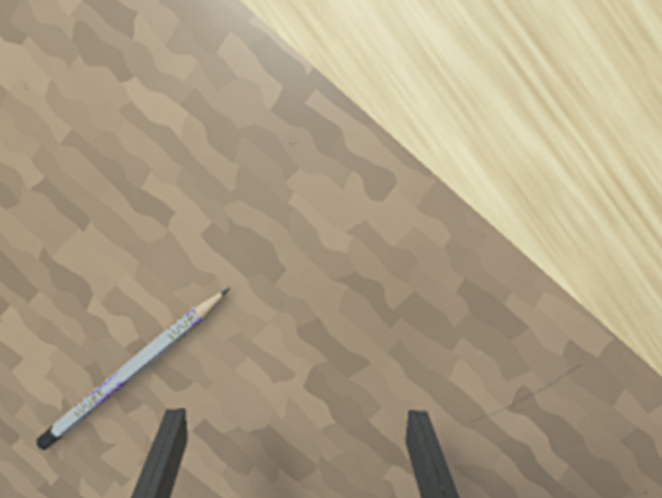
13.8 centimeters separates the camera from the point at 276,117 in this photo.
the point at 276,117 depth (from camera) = 13.8 centimeters
